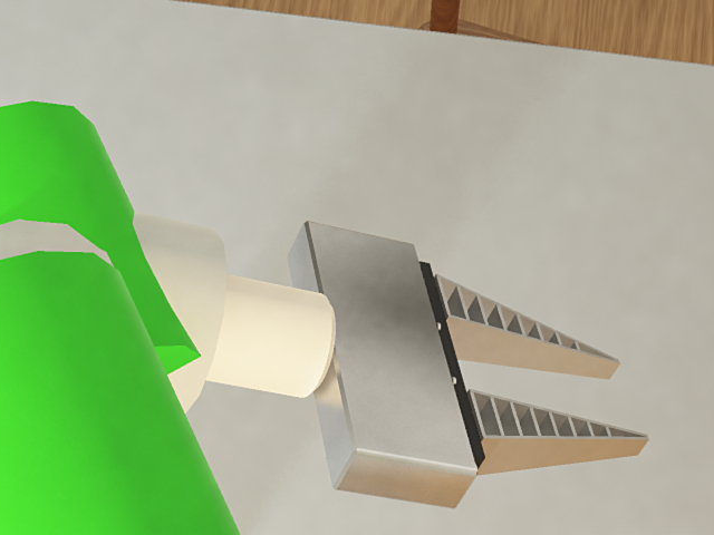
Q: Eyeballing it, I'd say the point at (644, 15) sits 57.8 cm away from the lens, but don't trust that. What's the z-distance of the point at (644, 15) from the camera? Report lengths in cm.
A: 232.1 cm.
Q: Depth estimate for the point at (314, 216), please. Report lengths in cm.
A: 121.8 cm.
